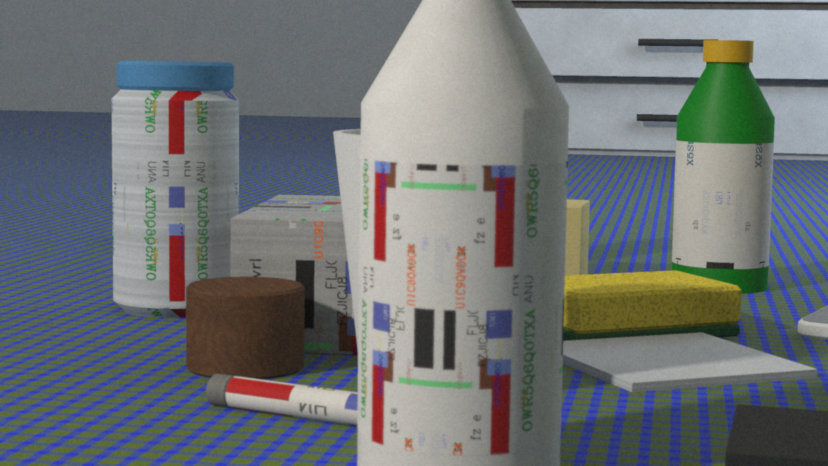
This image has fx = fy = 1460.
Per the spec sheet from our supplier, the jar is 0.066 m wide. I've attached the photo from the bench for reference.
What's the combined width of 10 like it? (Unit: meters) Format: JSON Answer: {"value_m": 0.66}
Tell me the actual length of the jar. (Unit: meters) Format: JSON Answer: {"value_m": 0.134}
